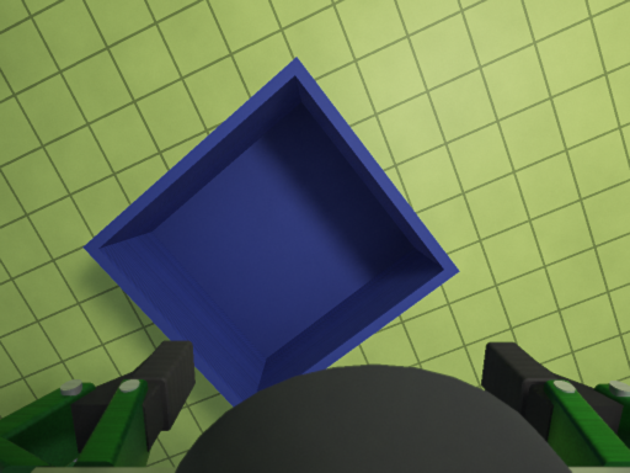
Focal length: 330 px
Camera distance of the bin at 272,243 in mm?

257 millimetres

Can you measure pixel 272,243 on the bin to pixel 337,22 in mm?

166 millimetres

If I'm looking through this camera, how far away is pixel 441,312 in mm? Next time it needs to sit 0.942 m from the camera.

268 millimetres

